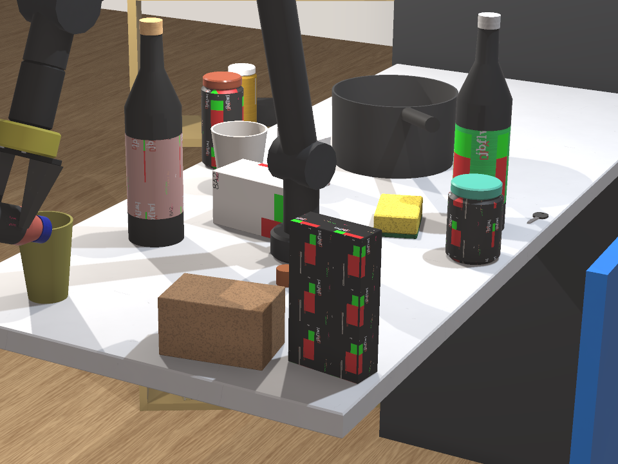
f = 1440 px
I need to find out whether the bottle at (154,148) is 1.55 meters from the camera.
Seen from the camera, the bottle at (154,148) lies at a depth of 1.89 meters.
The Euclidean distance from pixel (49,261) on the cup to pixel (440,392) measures 1.54 meters.
